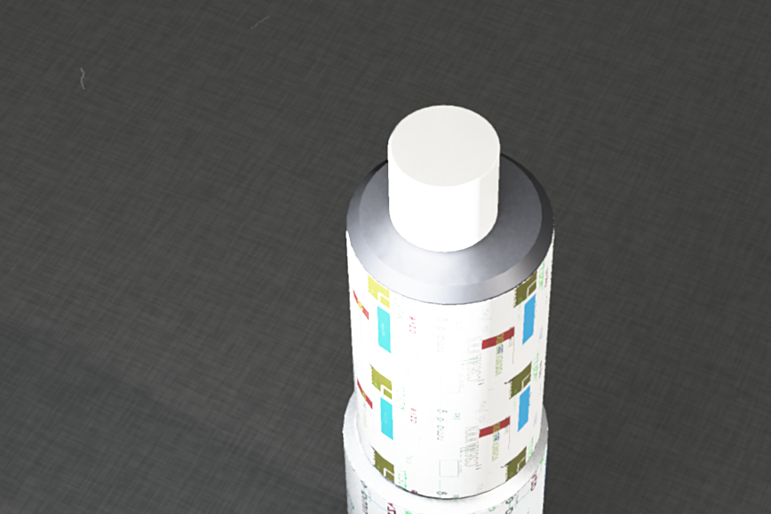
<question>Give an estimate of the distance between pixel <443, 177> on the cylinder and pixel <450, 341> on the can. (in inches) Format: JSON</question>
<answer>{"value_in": 2.3}</answer>
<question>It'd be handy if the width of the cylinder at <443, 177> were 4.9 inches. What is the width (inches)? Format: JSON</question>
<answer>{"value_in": 1.3}</answer>
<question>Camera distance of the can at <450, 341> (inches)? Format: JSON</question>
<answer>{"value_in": 27}</answer>
